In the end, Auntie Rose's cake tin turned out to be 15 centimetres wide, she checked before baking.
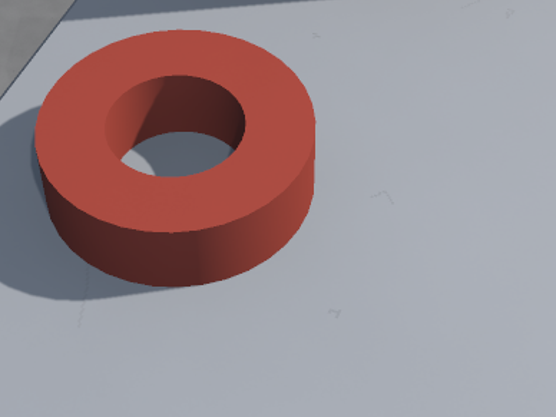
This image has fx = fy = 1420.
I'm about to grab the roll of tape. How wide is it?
6.1 centimetres

